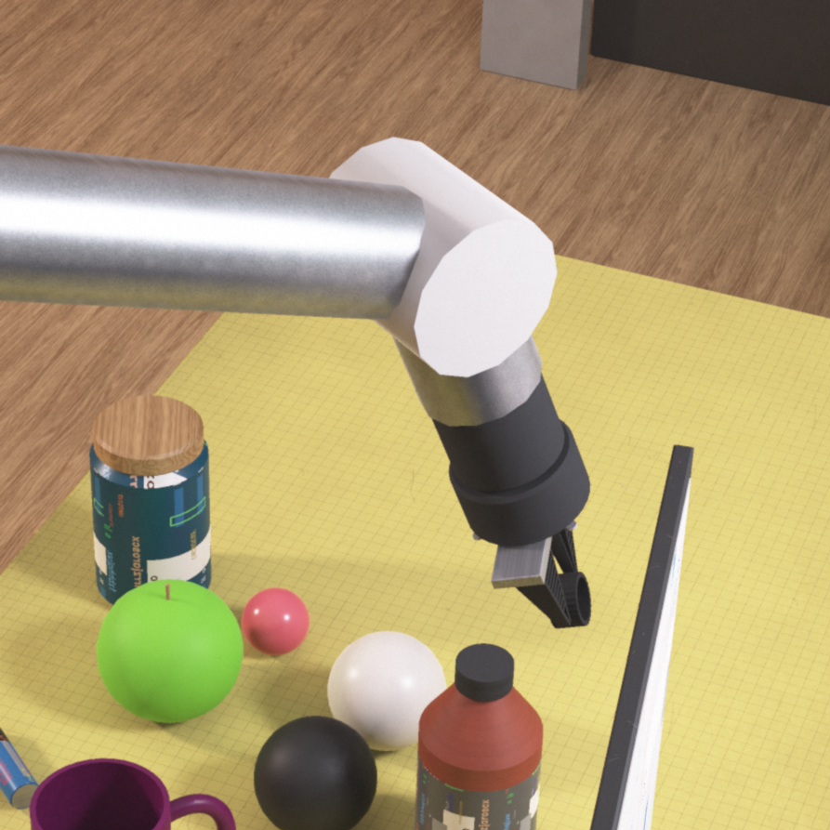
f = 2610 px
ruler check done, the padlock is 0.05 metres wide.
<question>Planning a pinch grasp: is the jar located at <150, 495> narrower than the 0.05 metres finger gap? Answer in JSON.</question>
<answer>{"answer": false}</answer>
